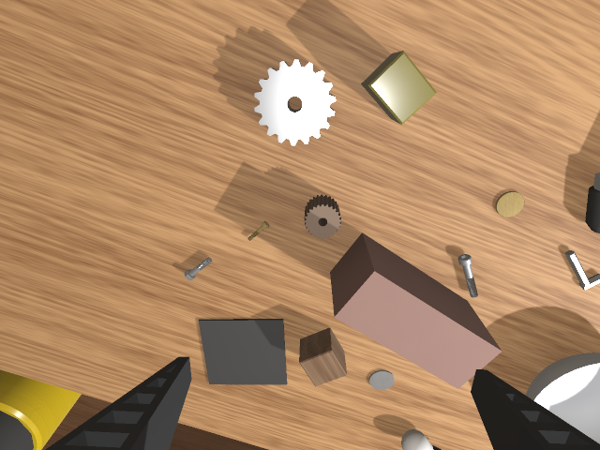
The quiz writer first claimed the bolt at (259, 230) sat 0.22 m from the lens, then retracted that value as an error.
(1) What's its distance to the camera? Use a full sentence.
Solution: The bolt at (259, 230) has a depth from the camera of 0.27 m.
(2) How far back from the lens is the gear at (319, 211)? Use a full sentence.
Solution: Measured from the camera, the gear at (319, 211) is 0.244 m away.
